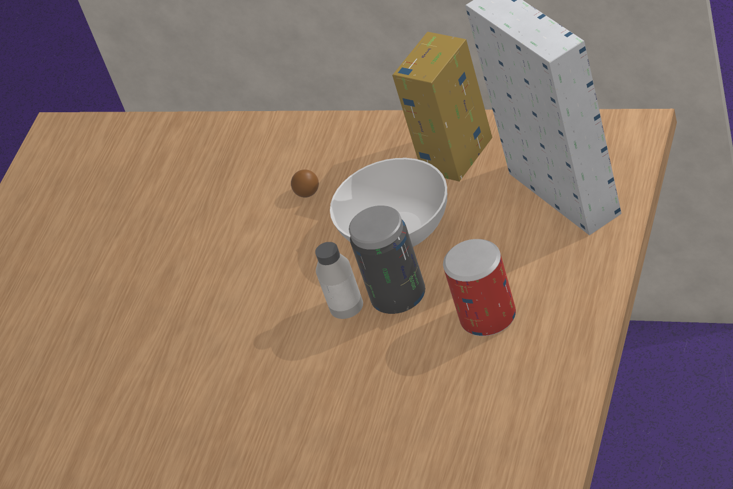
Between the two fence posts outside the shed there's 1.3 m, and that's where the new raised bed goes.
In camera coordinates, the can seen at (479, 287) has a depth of 2.5 m.
